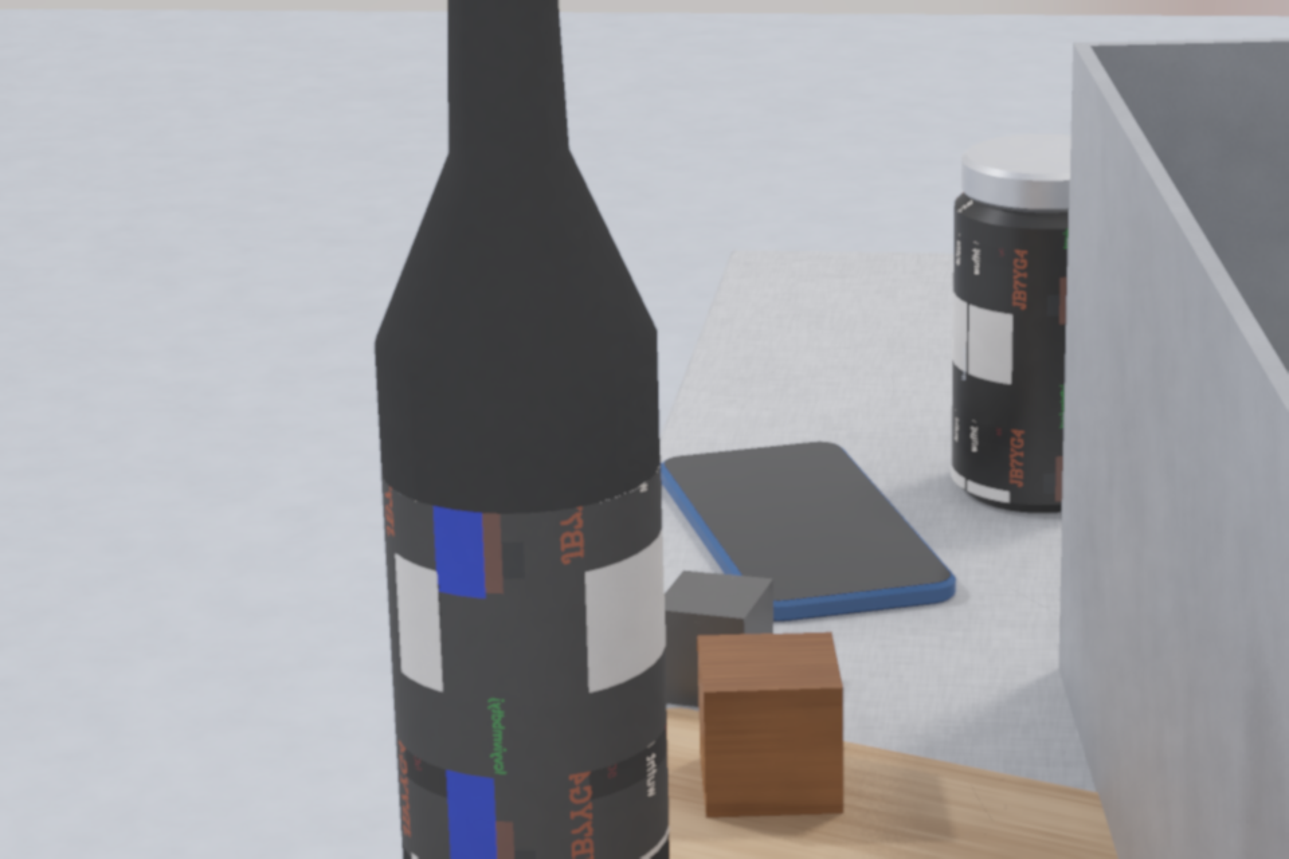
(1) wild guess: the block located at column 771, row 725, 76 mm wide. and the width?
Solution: Around 44 mm.
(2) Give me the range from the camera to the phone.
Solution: Around 1186 mm.
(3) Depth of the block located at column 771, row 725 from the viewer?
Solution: Around 966 mm.
